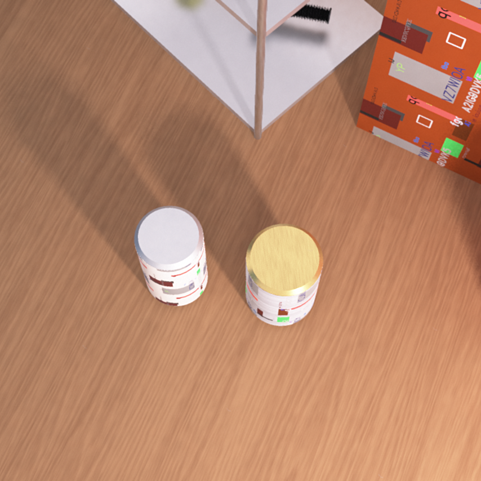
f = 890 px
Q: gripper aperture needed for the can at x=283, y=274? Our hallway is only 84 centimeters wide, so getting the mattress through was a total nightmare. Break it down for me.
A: Distance ≈ 84.4 cm
Opposite edges: (245, 273), (319, 276)
Apparent span = √((319 − 245)² + (276 − 273)²) = 74 px
Physical span = distance × apparent span / focal length = 84.4 × 74 / 890 = 7.0 cm
